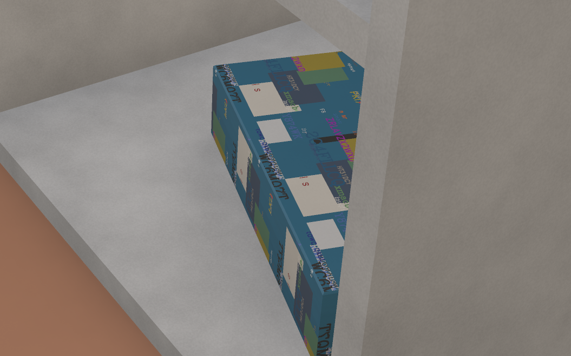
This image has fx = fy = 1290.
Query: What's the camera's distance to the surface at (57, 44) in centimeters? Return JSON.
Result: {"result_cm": 60.6}
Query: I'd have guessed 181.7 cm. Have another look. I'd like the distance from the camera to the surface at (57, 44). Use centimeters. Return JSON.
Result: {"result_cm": 60.6}
